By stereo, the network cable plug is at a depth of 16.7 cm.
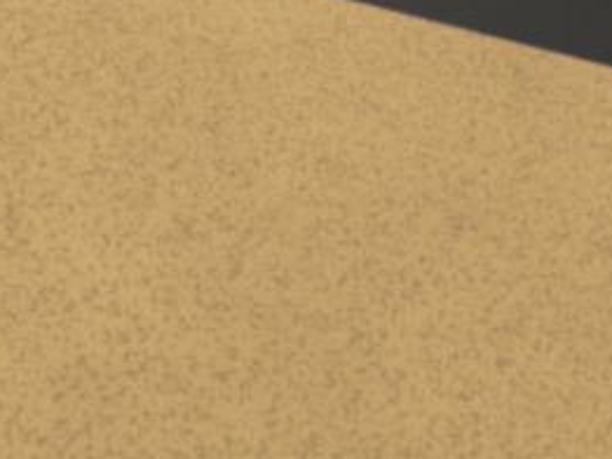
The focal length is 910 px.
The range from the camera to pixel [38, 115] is 18.8 cm.
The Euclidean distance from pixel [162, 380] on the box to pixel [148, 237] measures 3.1 cm.
